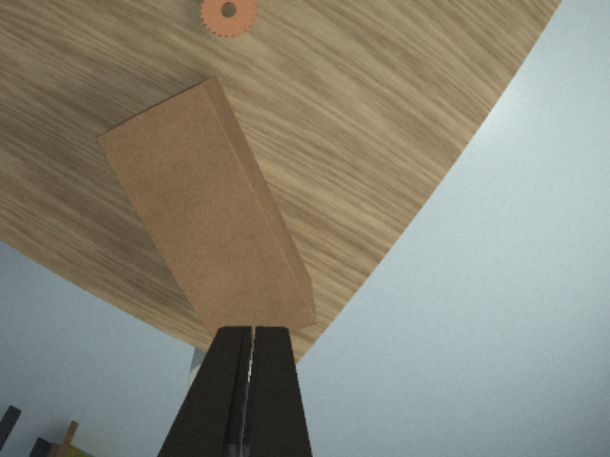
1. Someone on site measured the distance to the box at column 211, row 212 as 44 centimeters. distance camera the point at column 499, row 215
161 centimeters
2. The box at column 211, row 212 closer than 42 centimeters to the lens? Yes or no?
No
